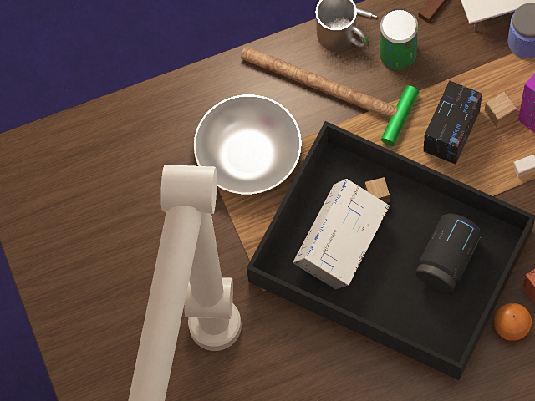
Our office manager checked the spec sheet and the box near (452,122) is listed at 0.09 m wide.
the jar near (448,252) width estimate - 0.1 m
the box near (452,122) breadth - 0.09 m
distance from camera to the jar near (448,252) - 4.44 m
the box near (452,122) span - 0.17 m
